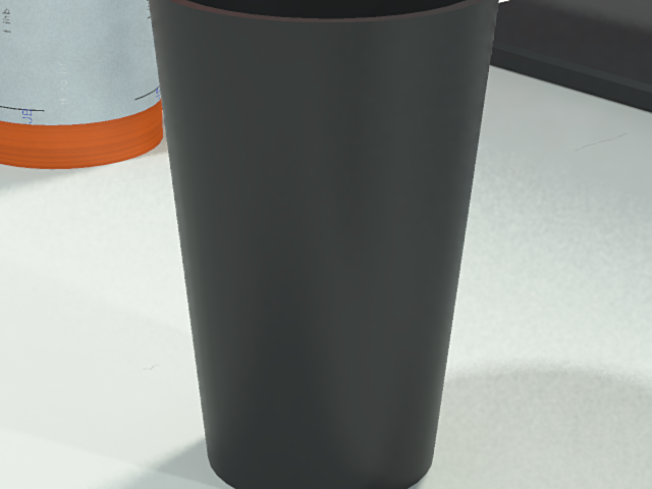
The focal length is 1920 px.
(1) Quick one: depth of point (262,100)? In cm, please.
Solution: roughly 37.3 cm
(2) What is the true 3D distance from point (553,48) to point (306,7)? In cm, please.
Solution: roughly 30.6 cm
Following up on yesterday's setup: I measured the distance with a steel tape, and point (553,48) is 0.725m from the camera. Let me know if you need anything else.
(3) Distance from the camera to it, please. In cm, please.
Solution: 72.5 cm
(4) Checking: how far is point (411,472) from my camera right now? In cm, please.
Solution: roughly 42.1 cm
